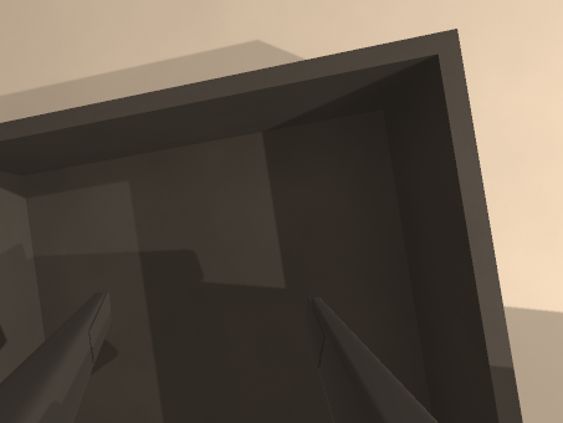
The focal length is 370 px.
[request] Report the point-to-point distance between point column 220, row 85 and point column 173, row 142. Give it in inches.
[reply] The distance is about 2.4 in.
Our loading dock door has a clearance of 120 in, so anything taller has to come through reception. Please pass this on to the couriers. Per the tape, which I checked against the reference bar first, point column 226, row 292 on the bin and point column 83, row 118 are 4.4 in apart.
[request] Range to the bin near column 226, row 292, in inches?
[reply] Depth: 7.8 in.
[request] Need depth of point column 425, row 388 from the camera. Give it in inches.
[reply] It's 7.9 in away.
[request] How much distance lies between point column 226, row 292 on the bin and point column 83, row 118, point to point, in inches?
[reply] I get 4.4 in.
